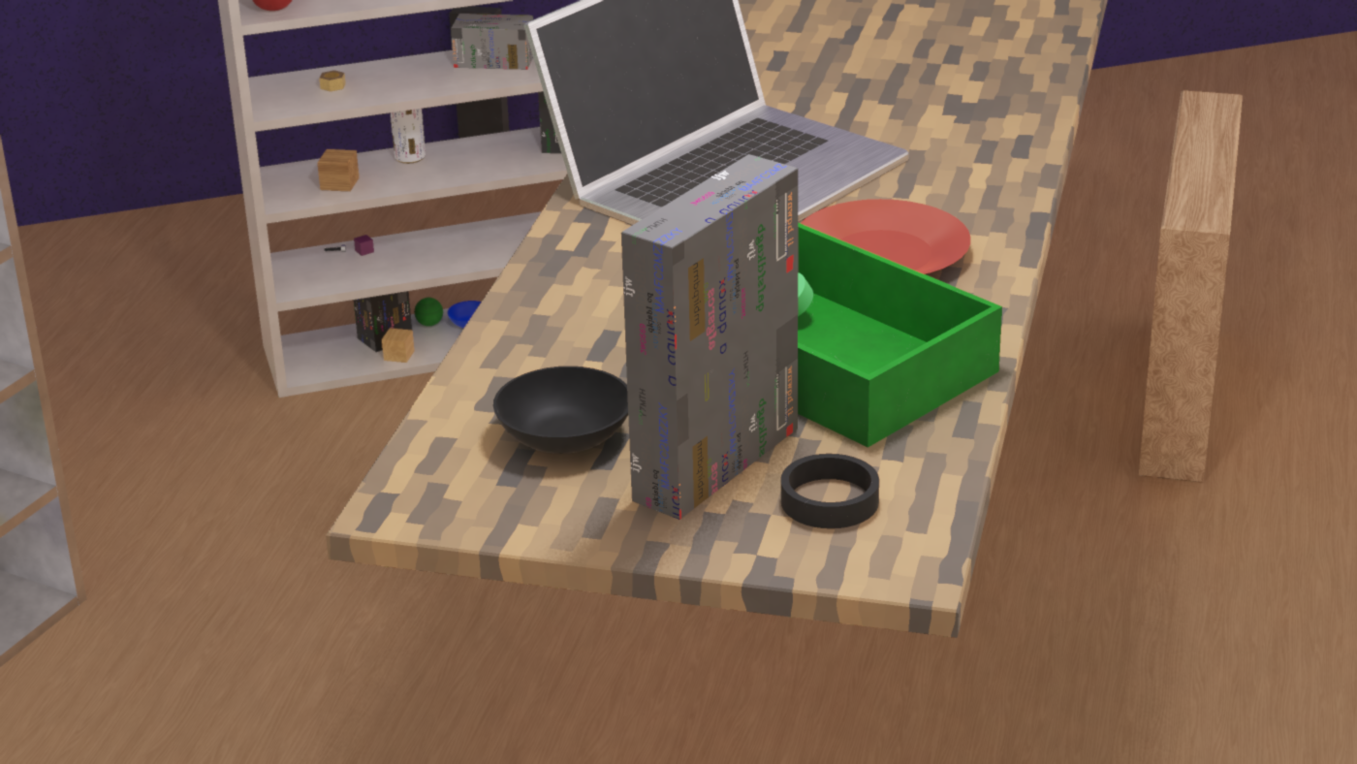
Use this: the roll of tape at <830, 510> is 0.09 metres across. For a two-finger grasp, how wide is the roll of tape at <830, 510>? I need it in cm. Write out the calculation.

True span = 9.0 cm (from the question)
So the width is 9.0 cm.
